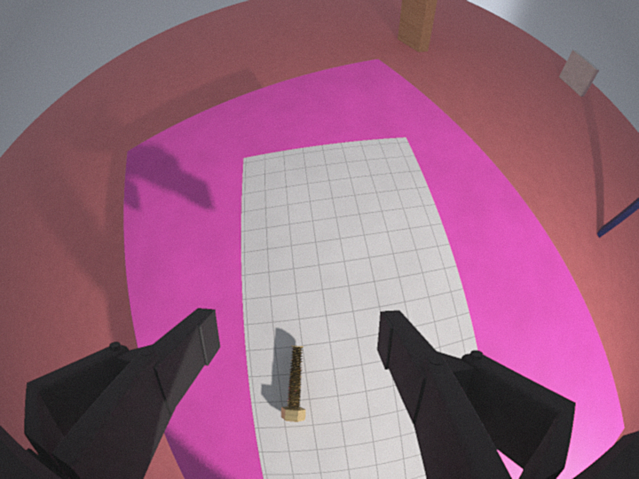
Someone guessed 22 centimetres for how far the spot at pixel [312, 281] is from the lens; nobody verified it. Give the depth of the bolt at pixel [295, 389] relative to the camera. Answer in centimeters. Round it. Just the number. 20
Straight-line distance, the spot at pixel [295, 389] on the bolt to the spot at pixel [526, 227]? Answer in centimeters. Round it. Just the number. 32
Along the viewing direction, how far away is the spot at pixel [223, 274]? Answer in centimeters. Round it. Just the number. 26
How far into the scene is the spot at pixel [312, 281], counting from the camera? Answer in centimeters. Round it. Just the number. 26
